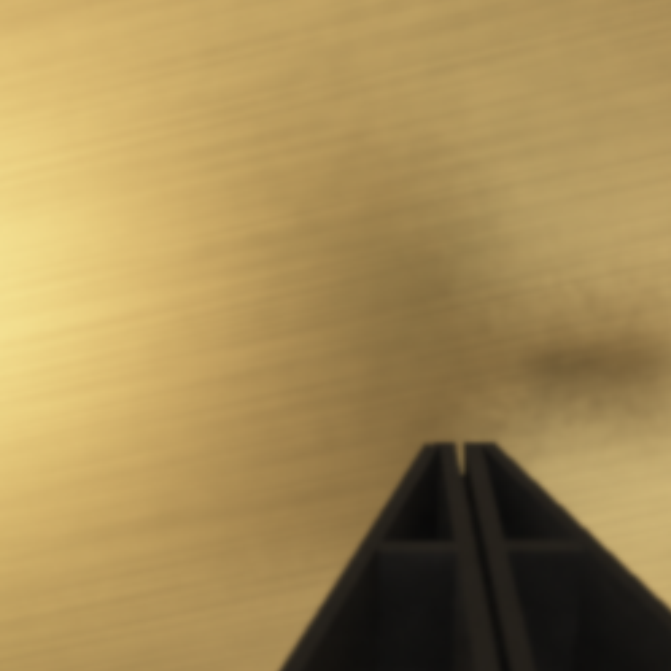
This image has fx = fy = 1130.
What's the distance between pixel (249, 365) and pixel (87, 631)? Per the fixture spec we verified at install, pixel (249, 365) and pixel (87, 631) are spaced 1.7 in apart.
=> 1.7 in
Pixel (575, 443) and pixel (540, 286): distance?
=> approx. 0.8 in
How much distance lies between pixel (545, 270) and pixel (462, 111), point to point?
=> approx. 0.9 in
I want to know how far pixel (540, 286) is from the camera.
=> approx. 5.5 in
